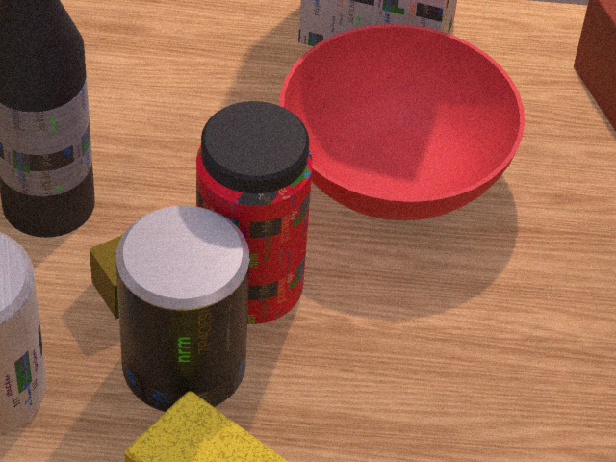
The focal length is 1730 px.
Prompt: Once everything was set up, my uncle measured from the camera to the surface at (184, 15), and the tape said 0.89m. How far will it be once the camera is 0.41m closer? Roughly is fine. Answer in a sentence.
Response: That would be 0.48m.

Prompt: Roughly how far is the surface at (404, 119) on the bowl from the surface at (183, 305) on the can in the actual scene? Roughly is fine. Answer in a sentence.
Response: It comes to 0.21m.

